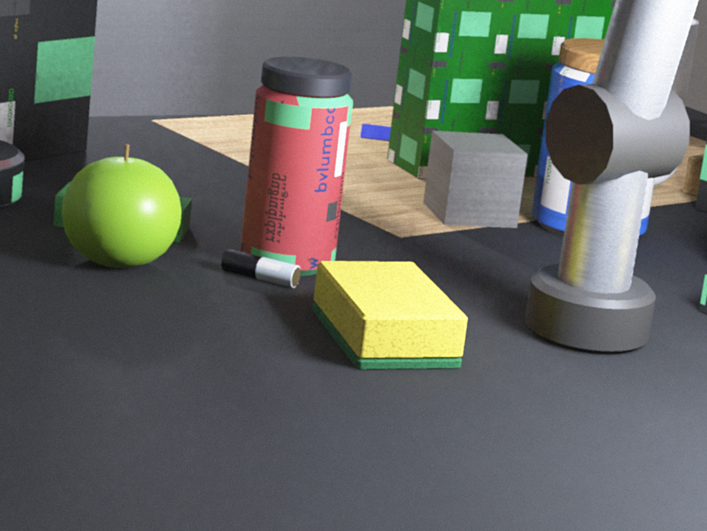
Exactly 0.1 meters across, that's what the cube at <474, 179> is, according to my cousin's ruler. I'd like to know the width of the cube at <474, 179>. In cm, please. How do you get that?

Actual size ≈ 10.0 cm, as given
There's nothing to calculate: the width is 10.0 cm.
